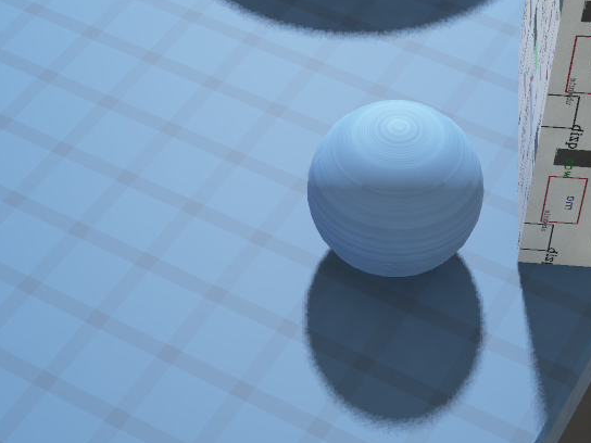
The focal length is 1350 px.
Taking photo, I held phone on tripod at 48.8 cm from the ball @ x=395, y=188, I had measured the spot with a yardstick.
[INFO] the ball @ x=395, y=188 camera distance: 48.8 cm
